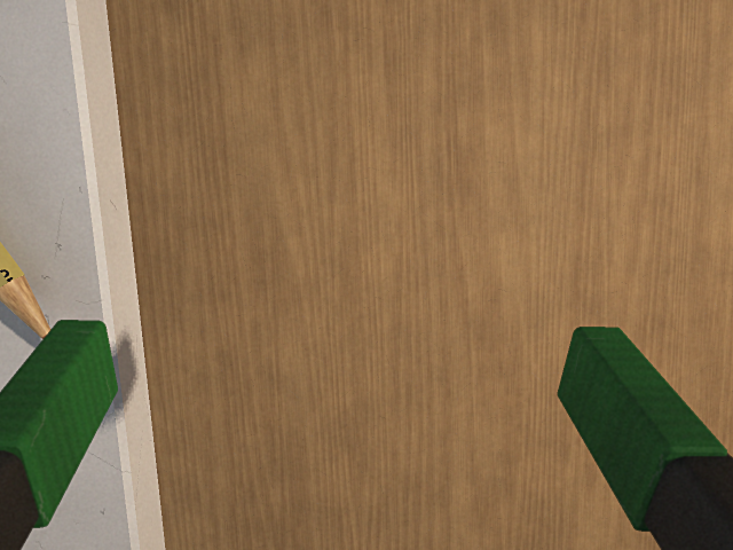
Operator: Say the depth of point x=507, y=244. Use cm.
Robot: 83.6
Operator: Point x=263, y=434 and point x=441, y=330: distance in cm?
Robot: 31.4
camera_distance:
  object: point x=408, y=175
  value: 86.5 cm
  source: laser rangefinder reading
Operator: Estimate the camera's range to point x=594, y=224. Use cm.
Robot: 91.5
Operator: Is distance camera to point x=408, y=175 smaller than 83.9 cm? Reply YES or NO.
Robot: NO
